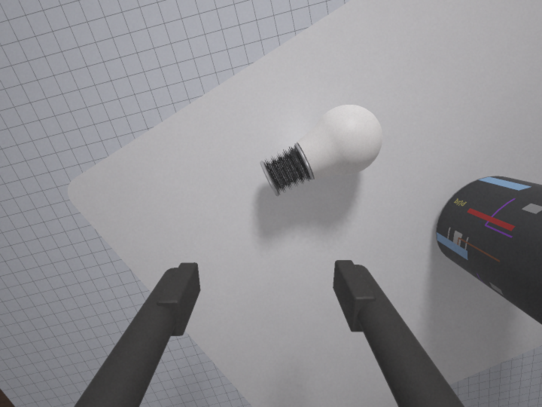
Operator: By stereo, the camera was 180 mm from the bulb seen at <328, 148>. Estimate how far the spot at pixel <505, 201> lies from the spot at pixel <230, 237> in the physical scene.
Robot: It comes to 231 mm.
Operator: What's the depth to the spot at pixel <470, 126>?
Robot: The depth is 227 mm.
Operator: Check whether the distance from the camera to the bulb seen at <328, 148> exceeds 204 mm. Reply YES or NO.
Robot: NO
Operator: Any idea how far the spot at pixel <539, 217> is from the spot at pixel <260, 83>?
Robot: It comes to 222 mm.
